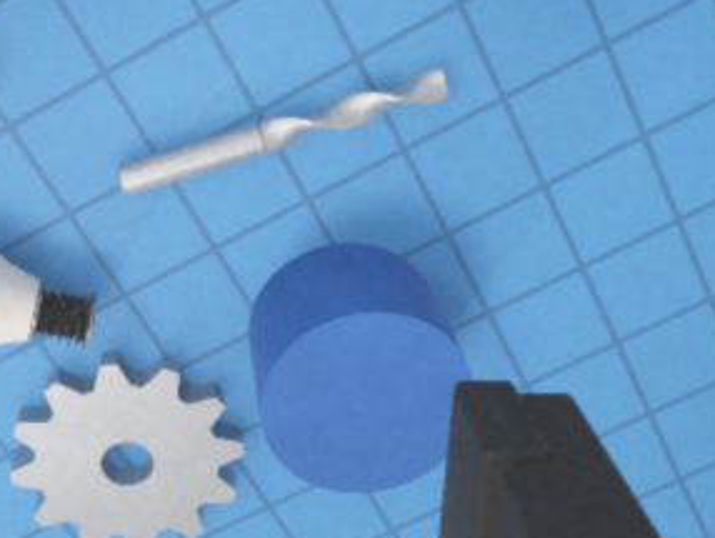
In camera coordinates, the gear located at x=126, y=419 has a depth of 26 cm.
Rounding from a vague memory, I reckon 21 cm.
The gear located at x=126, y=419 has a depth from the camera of 26 cm.
